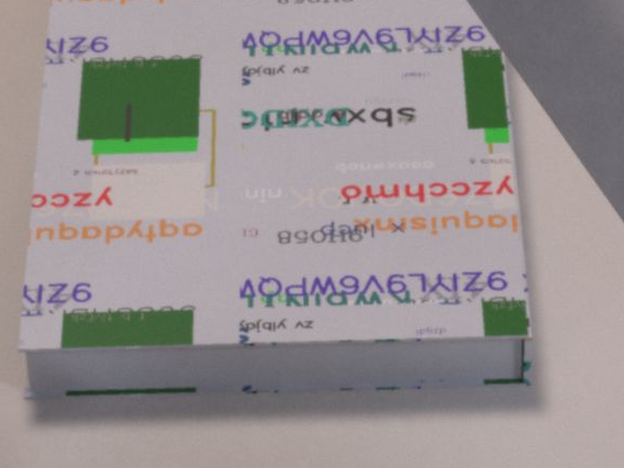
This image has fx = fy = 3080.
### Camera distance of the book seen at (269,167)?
Maybe 86.4 centimetres.

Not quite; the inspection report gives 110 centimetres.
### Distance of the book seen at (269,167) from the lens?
110 centimetres.

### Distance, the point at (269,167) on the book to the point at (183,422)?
Straight line: 11.2 centimetres.

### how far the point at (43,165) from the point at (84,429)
It comes to 11.7 centimetres.

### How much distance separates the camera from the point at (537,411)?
The camera is 103.3 centimetres from the point at (537,411).

